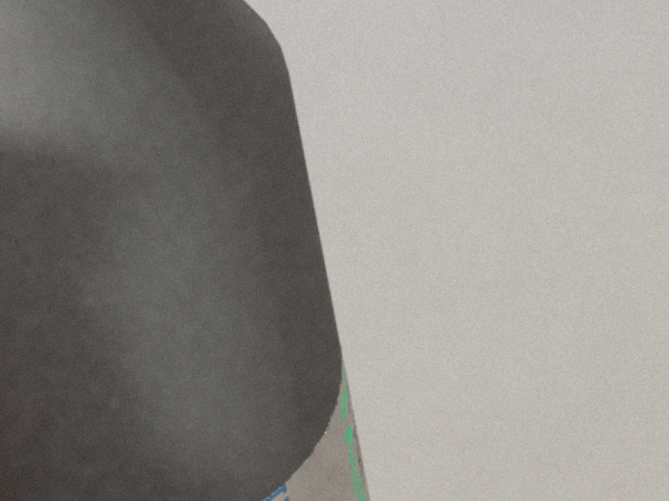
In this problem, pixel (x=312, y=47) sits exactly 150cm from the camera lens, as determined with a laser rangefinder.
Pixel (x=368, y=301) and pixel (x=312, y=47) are 18cm apart.
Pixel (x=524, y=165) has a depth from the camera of 142cm.
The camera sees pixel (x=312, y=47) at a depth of 150cm.
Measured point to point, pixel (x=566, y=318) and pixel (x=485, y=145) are 12cm apart.
